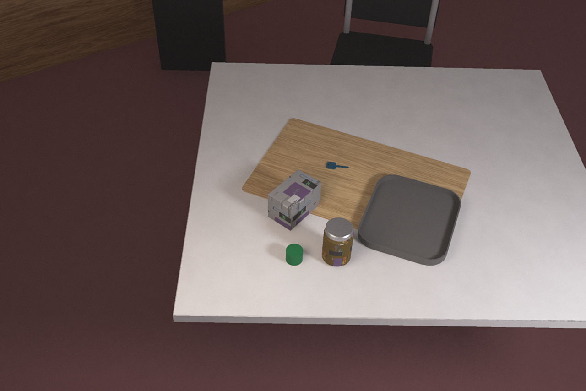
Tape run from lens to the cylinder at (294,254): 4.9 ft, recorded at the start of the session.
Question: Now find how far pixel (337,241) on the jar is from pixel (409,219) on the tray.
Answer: About 0.8 ft

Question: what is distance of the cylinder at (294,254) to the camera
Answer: 4.9 ft

